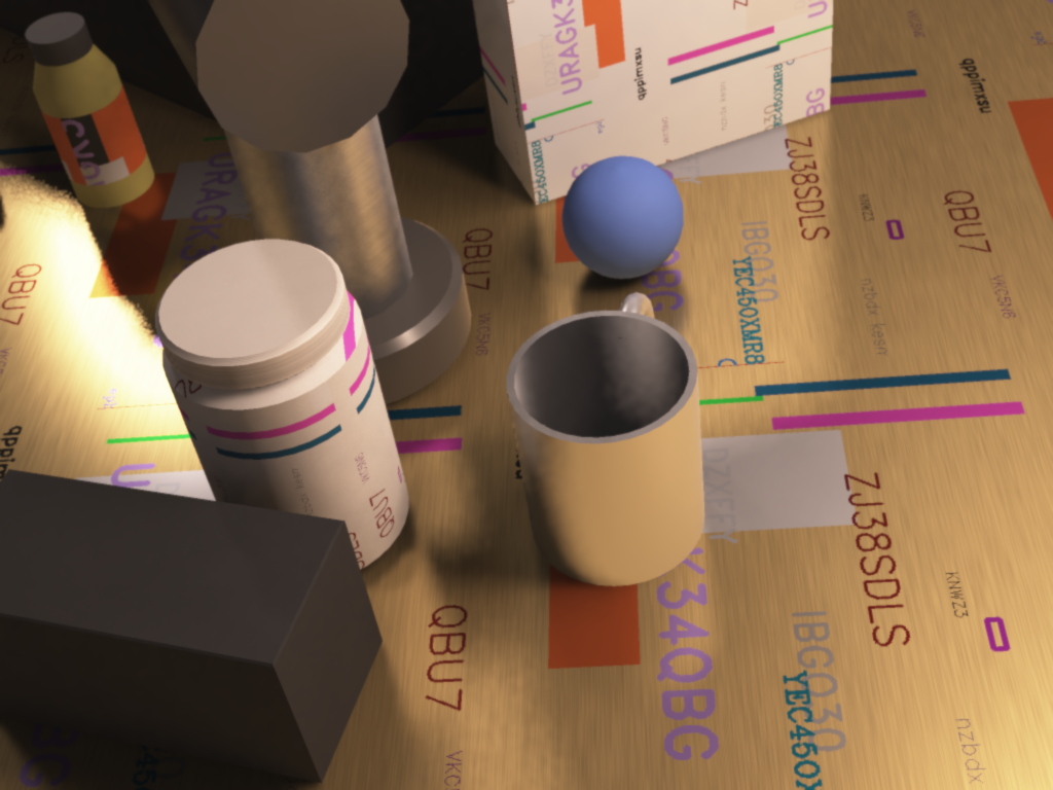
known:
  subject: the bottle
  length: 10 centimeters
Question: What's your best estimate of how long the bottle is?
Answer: 10 centimeters

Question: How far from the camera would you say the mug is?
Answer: 50.3 centimeters

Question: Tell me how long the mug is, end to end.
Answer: 10.3 centimeters

